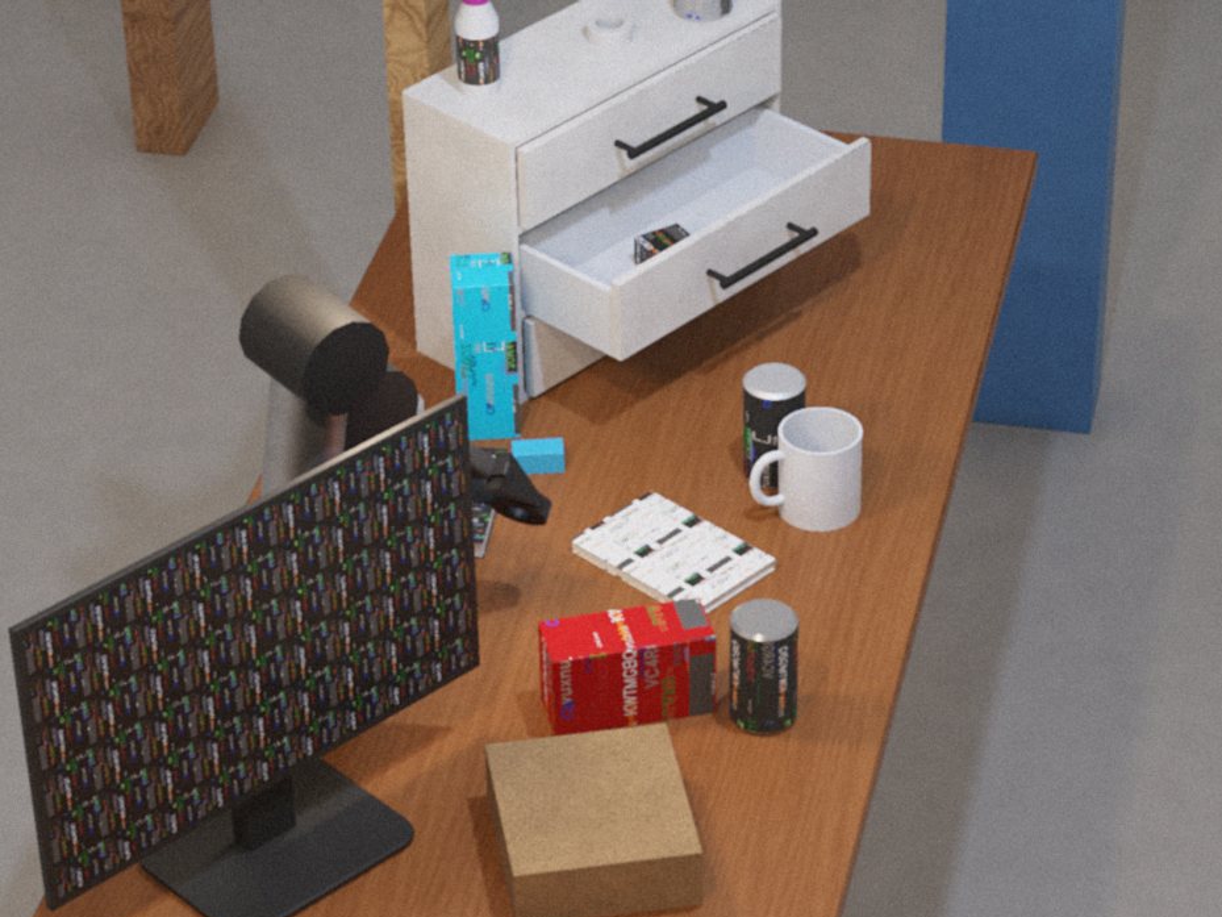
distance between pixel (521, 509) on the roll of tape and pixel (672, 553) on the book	0.2 meters
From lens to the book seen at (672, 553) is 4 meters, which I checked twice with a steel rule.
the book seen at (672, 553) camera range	4 meters
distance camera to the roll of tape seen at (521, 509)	3.9 meters
